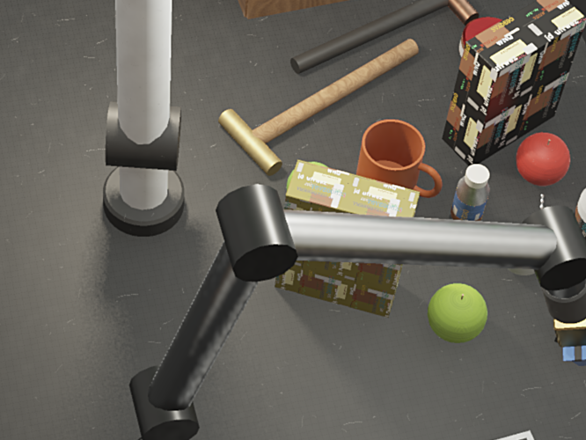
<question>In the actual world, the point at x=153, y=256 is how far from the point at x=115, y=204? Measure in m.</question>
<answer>0.08 m.</answer>
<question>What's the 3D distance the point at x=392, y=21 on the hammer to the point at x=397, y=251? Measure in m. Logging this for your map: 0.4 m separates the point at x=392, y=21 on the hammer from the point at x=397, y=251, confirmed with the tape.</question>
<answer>0.4 m.</answer>
